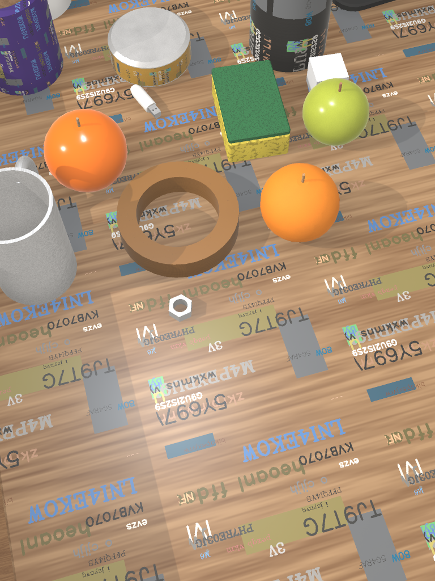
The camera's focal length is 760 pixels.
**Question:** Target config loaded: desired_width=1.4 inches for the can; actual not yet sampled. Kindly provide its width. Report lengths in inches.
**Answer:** 3.3 inches

